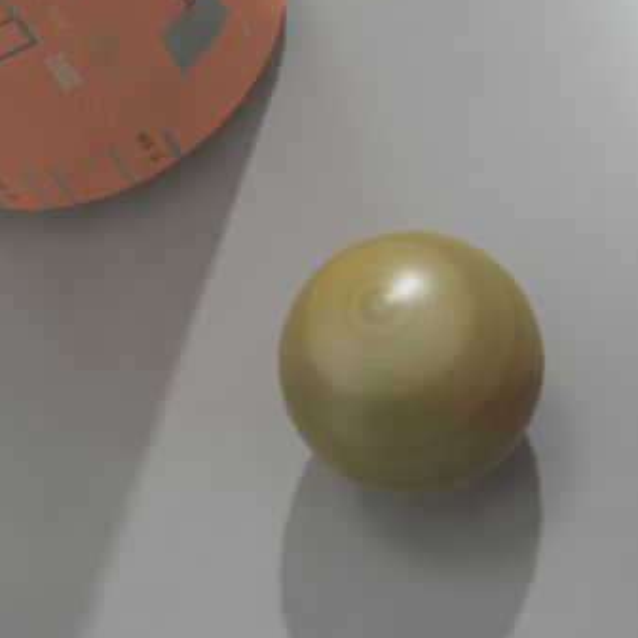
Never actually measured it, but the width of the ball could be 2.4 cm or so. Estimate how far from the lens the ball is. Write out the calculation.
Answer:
True size ≈ 3.8 cm
Edges: (278, 363), (544, 363)
Apparent size = 544 − 278 = 266 px
Focal length ≈ 1530 px
Depth = focal length × true size ÷ apparent size = 1530 × 3.8 ÷ 266 = 21.9 cm
